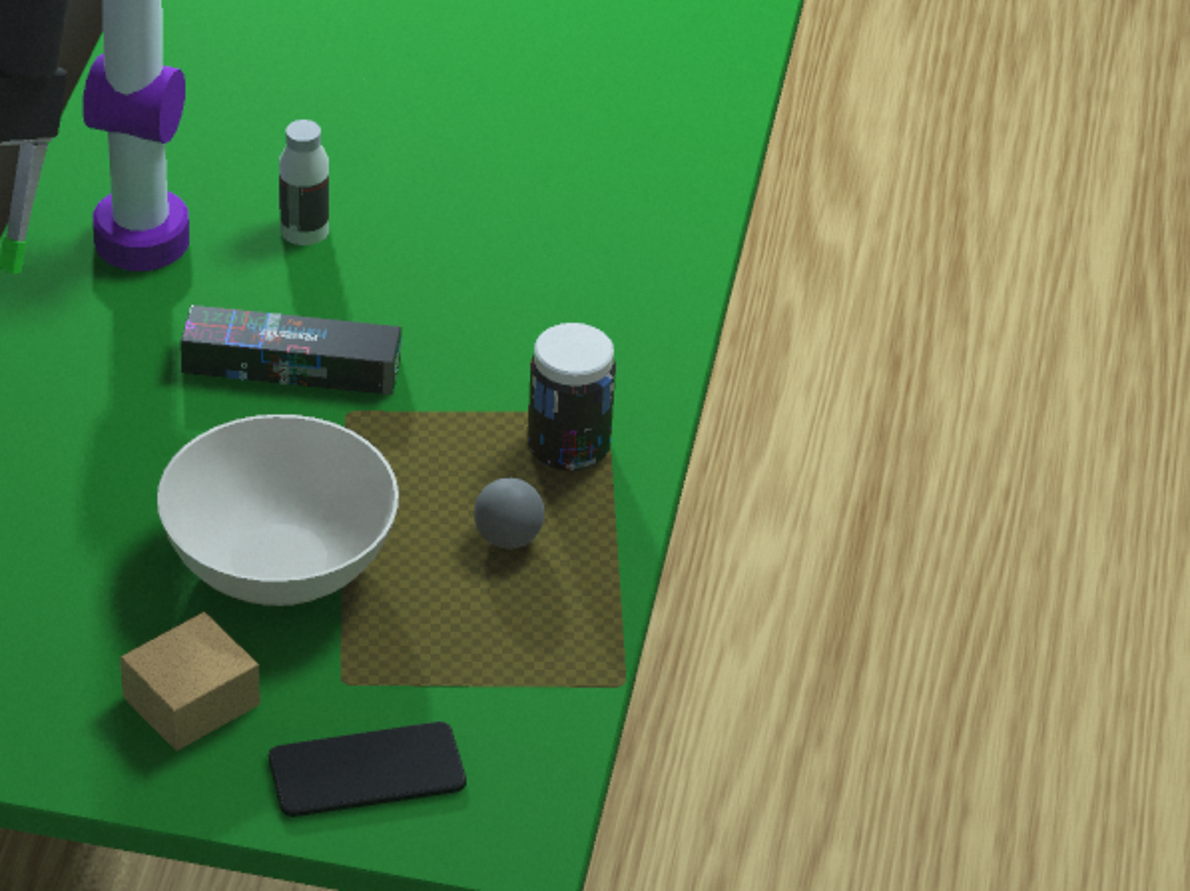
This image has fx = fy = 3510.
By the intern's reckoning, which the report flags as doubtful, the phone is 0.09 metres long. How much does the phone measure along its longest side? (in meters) Approximately 0.14 metres.
